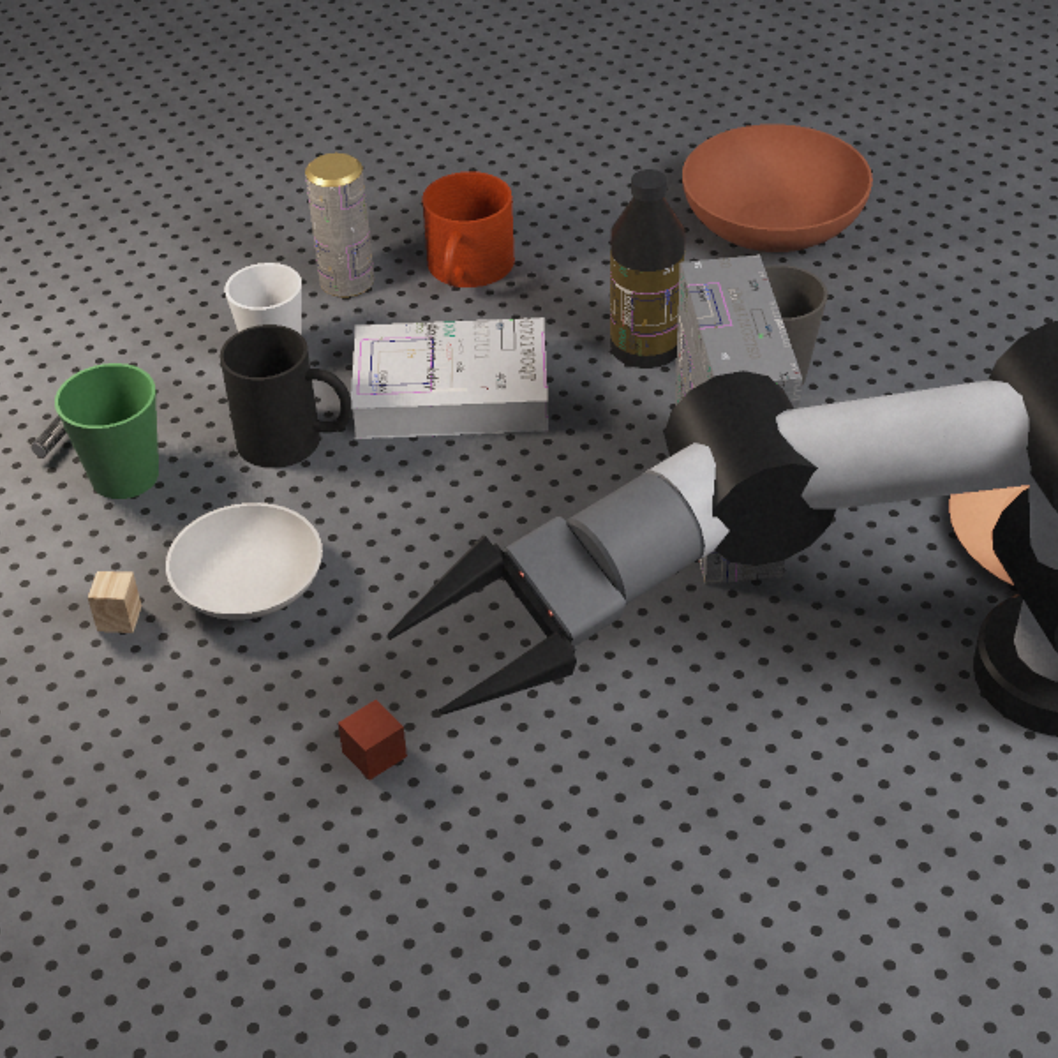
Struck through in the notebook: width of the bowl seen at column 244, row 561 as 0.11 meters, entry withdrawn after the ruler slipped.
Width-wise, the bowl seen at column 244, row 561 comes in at 0.12 meters.
